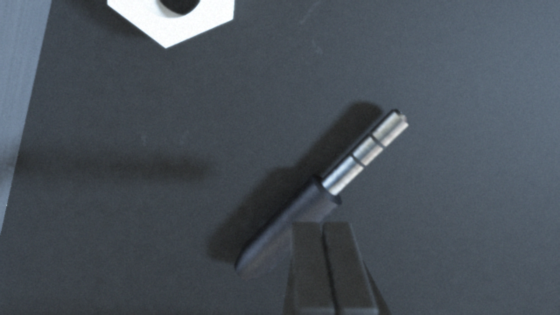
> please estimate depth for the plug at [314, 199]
10.1 cm
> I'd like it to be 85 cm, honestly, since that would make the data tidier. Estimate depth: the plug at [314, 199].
10.1 cm
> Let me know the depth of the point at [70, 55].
9.7 cm
